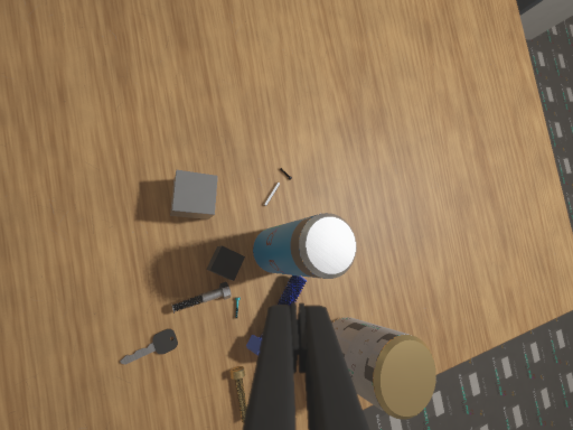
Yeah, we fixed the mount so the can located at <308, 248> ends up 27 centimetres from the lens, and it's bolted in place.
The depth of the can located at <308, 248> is 27 centimetres.
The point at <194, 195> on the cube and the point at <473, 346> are 51 centimetres apart.
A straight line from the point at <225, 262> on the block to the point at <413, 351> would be 22.1 centimetres long.
